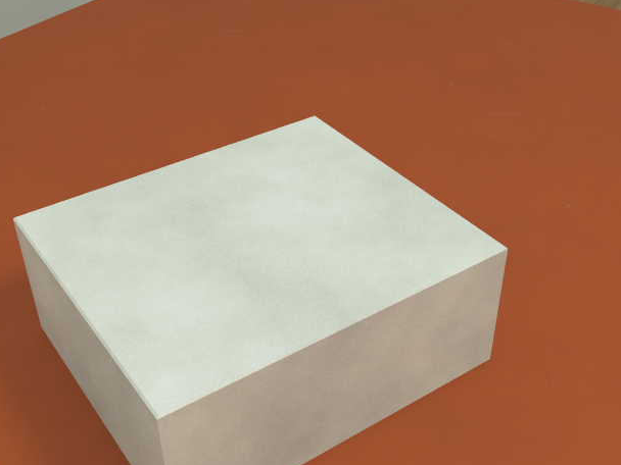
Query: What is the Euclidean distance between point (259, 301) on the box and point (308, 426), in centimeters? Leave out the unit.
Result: 4.5
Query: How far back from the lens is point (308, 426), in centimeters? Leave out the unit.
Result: 27.9
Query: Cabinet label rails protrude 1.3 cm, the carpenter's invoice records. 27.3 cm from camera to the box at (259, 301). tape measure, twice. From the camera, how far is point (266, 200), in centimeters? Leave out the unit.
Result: 31.9
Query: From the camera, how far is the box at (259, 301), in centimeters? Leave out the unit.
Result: 27.3
